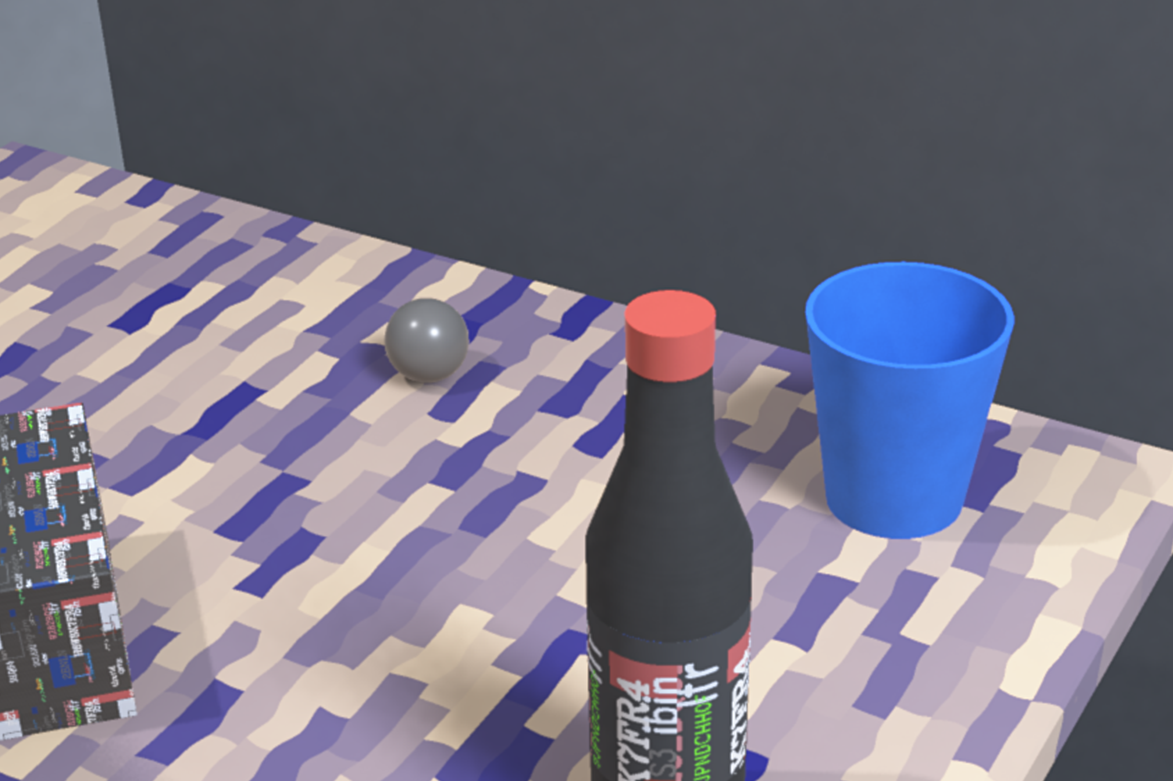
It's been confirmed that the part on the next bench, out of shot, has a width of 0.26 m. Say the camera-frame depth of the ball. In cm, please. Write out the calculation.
True span: about 4.1 cm
Edge pixels: (385, 340), (467, 340)
Apparent span = 467 - 385 = 82 px
Focal length: about 2210 px
Distance = focal length * true span / apparent span = 2210 * 4.1 / 82 = 110.5 cm
